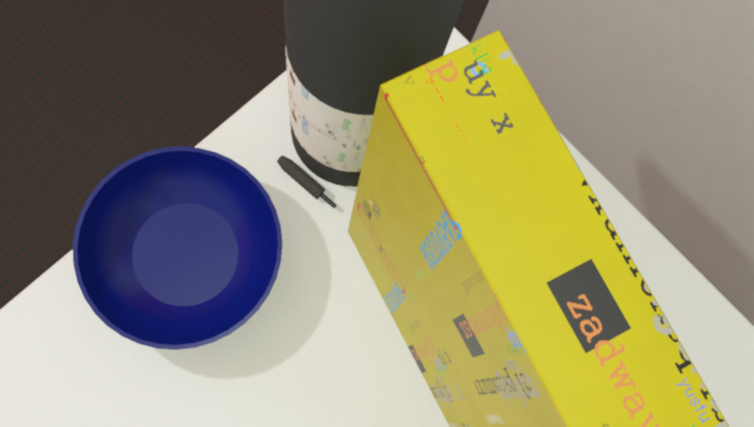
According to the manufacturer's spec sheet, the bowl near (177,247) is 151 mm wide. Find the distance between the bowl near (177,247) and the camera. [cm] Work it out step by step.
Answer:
True size ≈ 15.1 cm, as given
Edges: (73, 248), (281, 248)
Apparent size = 281 − 73 = 208 px
Focal length ≈ 850 px
Distance from the camera = focal length × true size / apparent size = 850 × 15.1 / 208 = 61.7 cm
